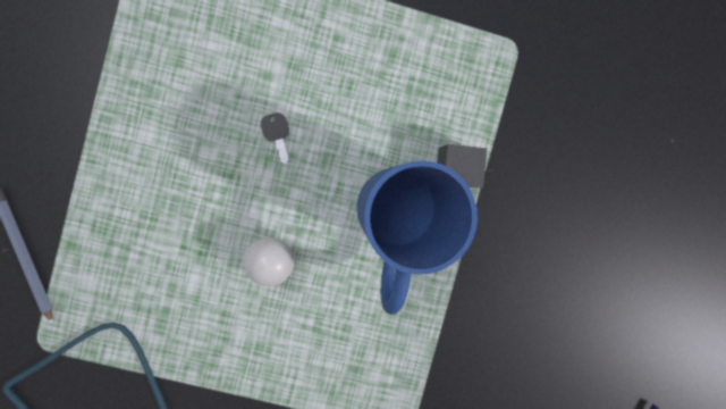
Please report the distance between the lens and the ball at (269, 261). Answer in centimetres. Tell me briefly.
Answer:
Around 29.1 centimetres.
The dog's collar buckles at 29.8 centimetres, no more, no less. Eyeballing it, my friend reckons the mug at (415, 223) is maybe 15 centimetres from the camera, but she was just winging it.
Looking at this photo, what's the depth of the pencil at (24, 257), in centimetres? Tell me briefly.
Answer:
Somewhere near 30.9 centimetres.
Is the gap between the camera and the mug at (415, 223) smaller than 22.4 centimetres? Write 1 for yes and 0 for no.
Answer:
0
